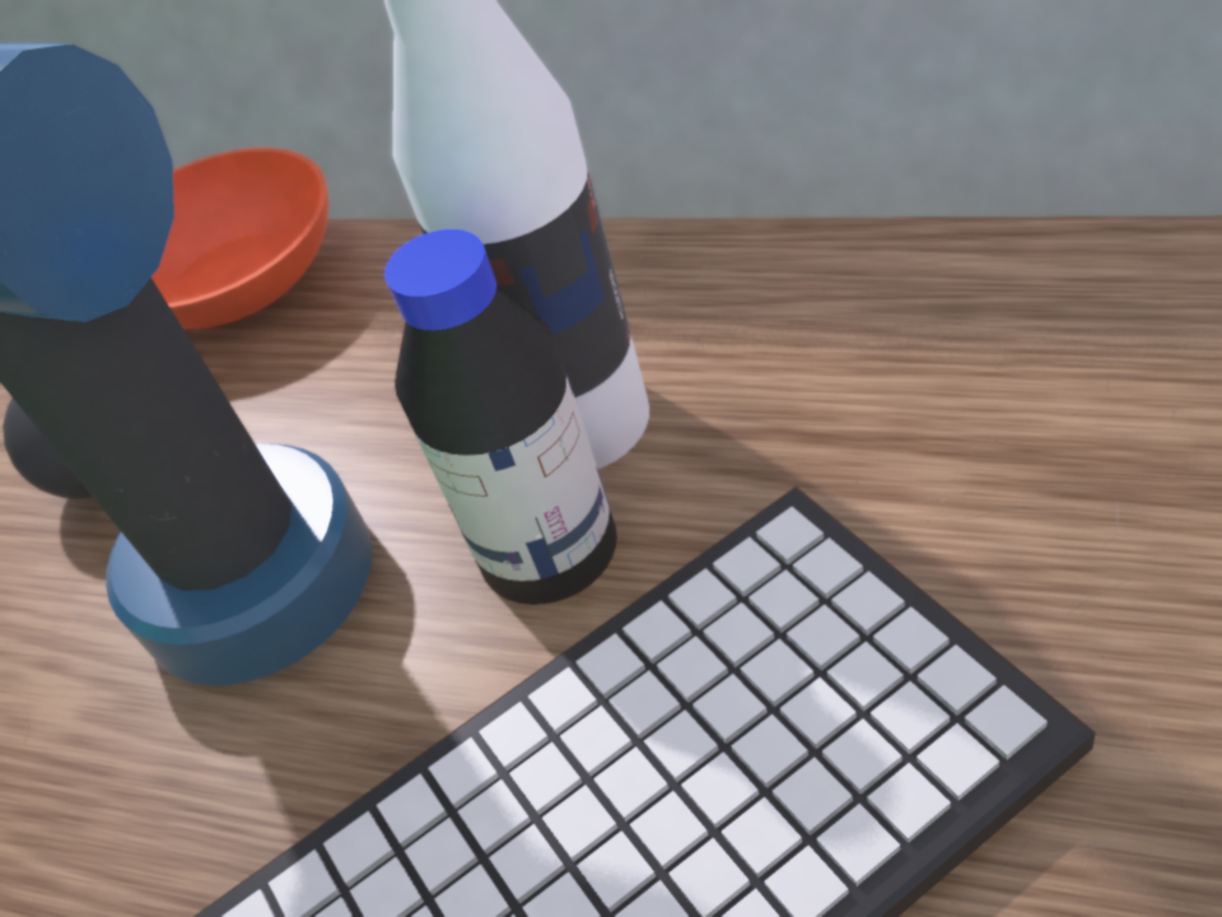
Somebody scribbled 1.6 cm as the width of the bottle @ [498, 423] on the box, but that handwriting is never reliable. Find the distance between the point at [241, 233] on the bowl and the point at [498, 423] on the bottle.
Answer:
32.1 cm
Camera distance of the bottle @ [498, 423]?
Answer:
36.4 cm
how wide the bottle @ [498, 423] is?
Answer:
5 cm
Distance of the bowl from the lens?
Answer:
62.3 cm
